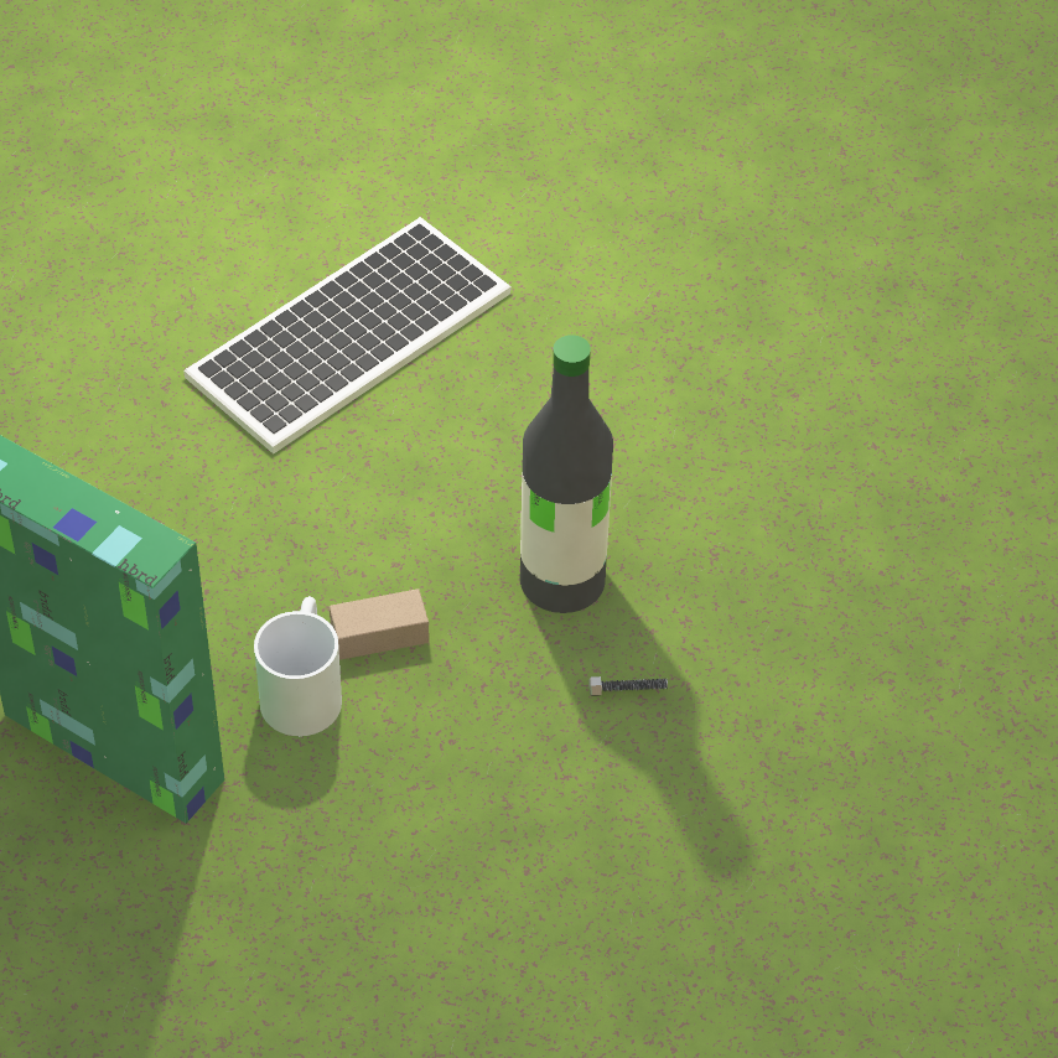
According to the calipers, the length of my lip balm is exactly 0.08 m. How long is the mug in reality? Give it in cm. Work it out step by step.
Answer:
Distance from the camera ≈ 239.4 cm
Opposite edges: (292, 612), (305, 734)
Size in pixels = √((305 − 292)² + (734 − 612)²) = 123 px
Focal length ≈ 2820 px
True size = distance from the camera × size in pixels ÷ focal length = 239.4 × 123 ÷ 2820 = 10.4 cm
